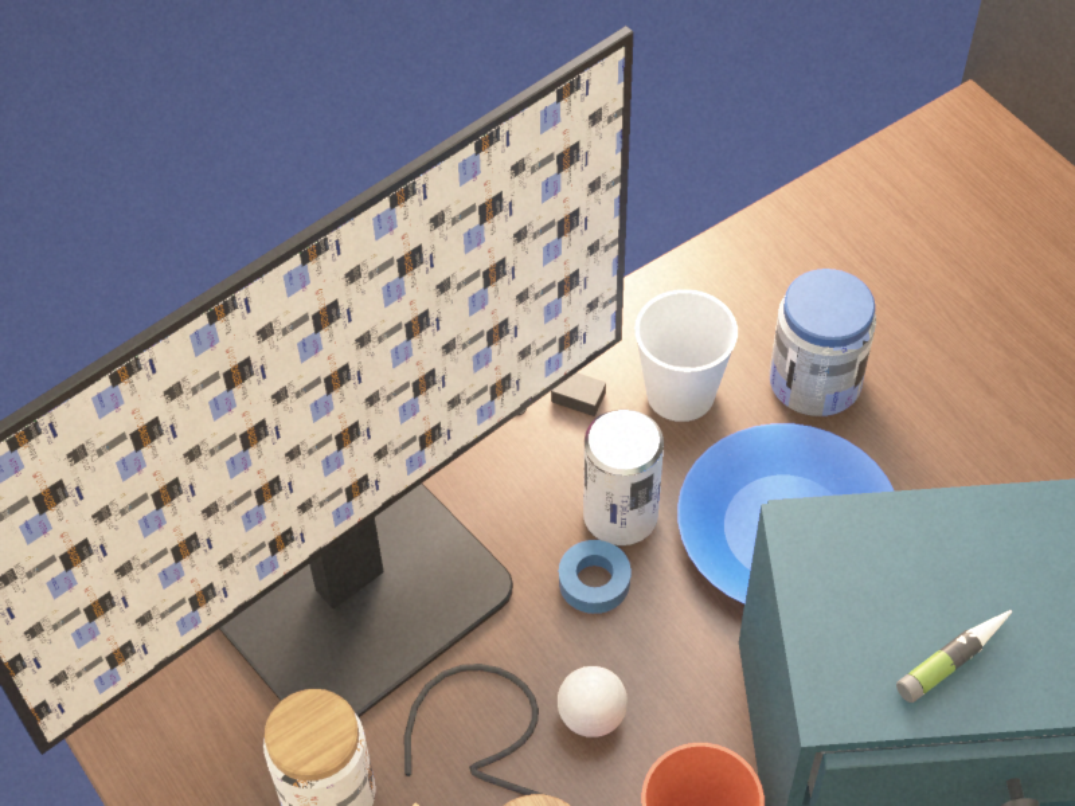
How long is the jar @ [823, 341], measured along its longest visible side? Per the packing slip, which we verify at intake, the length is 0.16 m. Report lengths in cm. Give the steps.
Actual span ≈ 16.0 cm (given)
No estimate is needed, so the answer is 16.0 cm.
